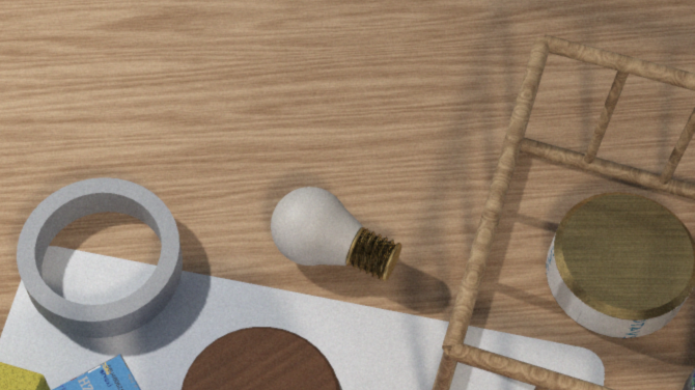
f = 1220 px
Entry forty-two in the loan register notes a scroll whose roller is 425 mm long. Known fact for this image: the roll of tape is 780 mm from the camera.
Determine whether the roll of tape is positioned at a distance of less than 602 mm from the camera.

No.

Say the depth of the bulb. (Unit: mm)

738 mm.

